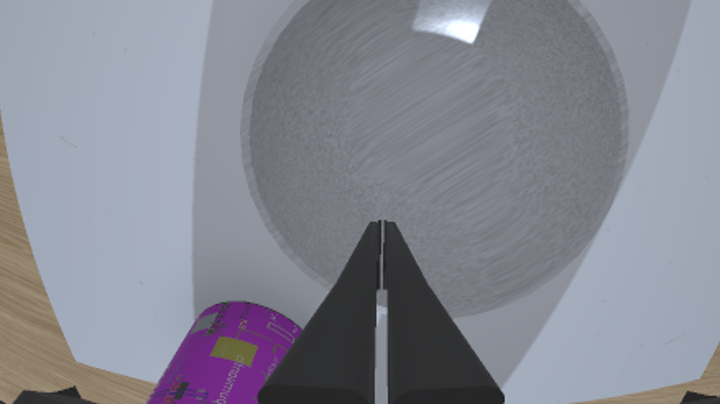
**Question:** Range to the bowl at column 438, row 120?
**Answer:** ~6.4 inches

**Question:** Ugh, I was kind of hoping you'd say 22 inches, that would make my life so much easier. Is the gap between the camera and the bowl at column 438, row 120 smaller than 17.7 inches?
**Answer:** yep

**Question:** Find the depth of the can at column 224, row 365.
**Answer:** ~6.4 inches

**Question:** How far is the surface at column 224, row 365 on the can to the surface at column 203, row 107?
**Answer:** ~4.4 inches

